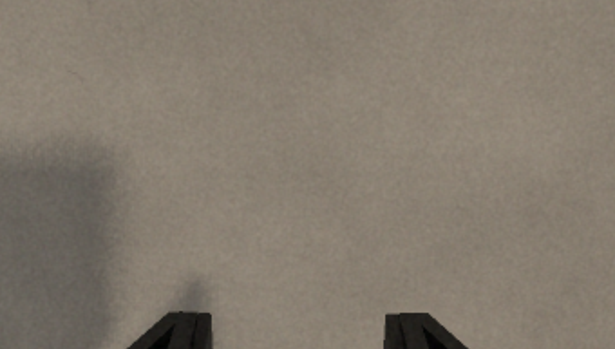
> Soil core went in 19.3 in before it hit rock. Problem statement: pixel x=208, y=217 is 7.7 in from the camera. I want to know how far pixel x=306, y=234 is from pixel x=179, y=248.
about 1.1 in
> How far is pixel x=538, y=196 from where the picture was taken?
about 7.5 in
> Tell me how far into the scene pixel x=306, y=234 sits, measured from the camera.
about 7.7 in
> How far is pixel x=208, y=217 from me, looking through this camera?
7.7 in
